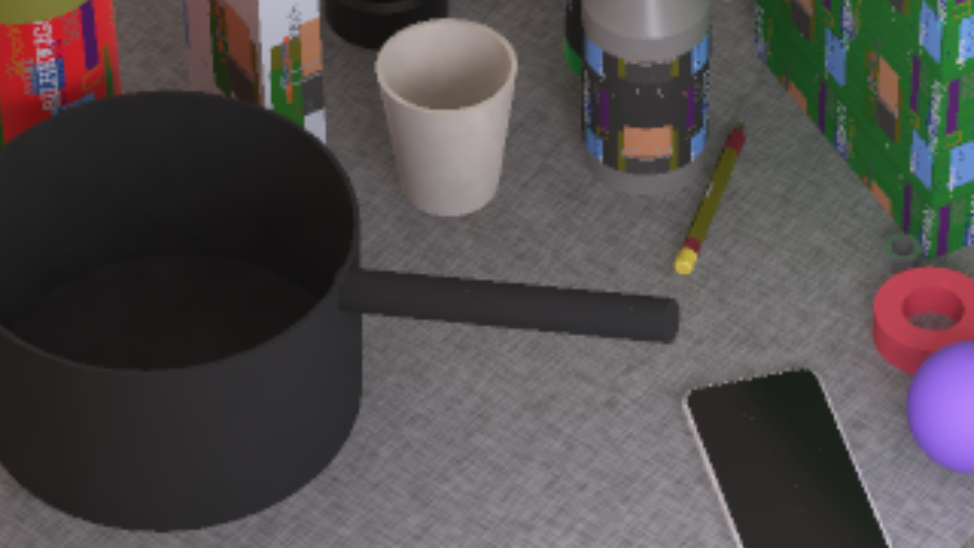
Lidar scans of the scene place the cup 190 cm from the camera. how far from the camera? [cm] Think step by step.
Depth: about 190.0 cm (as stated)
There's nothing to calculate: the depth is 190.0 cm.
